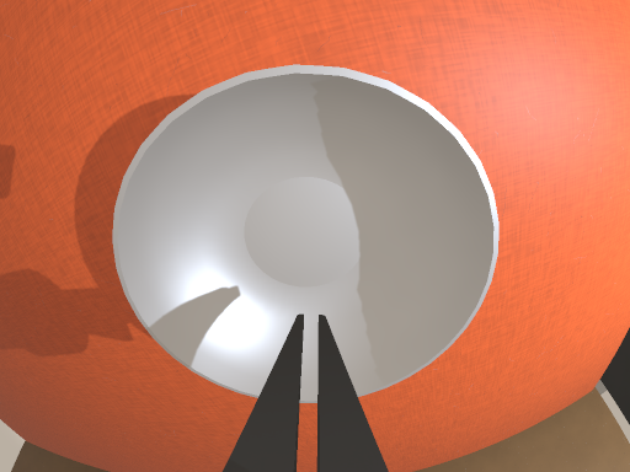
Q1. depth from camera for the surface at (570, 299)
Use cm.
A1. About 22.5cm

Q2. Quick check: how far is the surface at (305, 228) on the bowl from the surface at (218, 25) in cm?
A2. About 12.7cm

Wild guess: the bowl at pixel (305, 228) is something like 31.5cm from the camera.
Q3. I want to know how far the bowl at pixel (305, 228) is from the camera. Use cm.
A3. About 17.5cm

